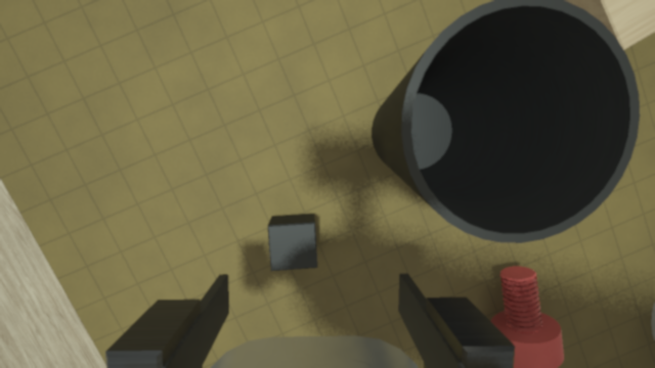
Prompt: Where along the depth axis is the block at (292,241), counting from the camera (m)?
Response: 0.196 metres.

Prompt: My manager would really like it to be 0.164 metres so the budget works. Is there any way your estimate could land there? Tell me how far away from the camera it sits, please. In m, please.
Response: 0.196 metres.

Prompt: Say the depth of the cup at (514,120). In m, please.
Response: 0.159 metres.

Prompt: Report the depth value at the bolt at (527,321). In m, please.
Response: 0.208 metres.

